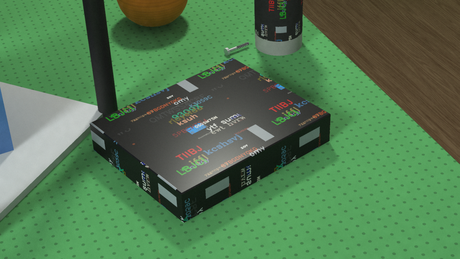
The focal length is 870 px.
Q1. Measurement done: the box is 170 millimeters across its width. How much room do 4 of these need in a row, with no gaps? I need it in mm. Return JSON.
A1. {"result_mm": 680}

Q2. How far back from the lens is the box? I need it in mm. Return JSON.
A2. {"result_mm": 745}

